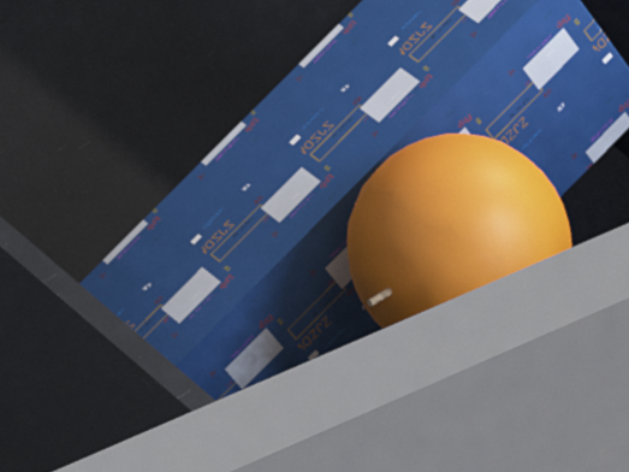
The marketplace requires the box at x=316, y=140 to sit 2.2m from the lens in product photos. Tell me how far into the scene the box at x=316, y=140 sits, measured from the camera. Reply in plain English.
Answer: The box at x=316, y=140 sits about 1.9m away.
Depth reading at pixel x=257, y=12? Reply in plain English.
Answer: Looks like 2.1m.
